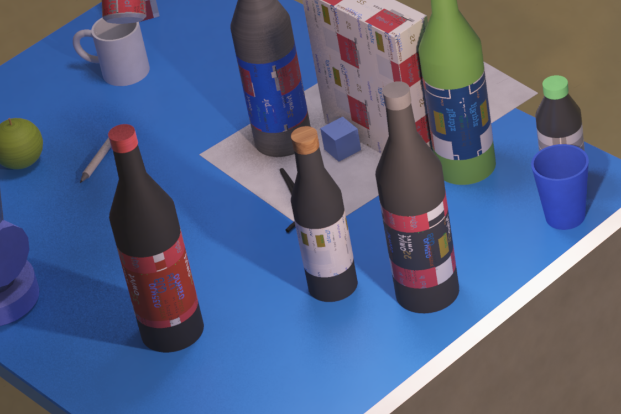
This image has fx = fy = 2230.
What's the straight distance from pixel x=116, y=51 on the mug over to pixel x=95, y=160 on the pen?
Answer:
0.18 m
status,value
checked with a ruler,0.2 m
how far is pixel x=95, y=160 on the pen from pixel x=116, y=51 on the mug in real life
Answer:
0.2 m
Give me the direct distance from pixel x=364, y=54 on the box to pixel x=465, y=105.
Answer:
0.16 m
